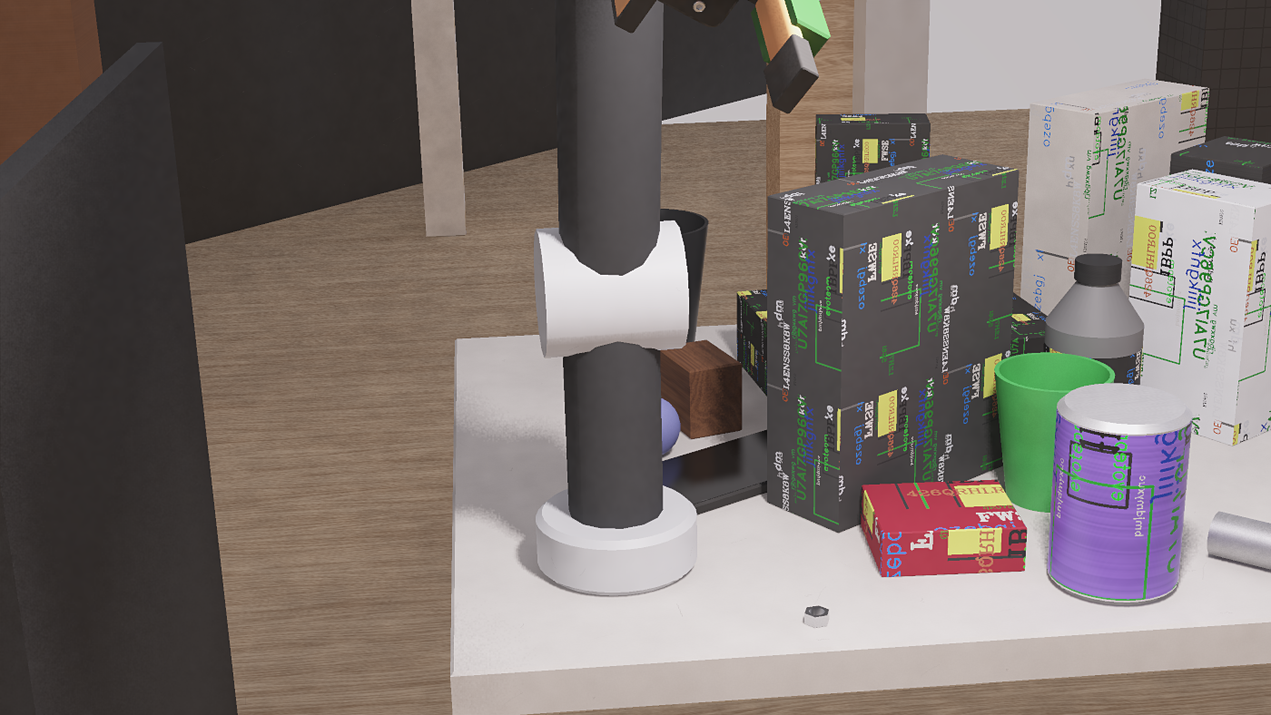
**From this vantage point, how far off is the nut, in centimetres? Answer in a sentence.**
That's 97.7 centimeters.

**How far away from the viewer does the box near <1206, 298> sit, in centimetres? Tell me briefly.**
Roughly 120.2 centimeters from the viewpoint.

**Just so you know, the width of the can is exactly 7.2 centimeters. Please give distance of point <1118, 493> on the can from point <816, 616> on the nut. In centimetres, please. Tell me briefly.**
Straight line: 18 centimeters.

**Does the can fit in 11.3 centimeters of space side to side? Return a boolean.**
True

